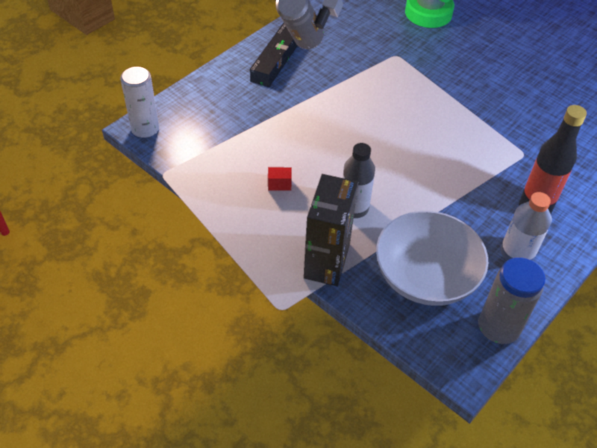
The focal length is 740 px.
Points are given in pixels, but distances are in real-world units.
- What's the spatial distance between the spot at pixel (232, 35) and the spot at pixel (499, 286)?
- 2.222 meters
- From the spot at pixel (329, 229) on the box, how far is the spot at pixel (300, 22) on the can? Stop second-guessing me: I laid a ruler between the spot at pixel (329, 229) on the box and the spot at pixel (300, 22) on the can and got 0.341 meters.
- 0.341 meters
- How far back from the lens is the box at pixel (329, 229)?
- 1.096 meters
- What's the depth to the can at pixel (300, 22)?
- 1.171 meters
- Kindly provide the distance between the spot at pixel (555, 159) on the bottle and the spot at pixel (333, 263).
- 0.4 meters
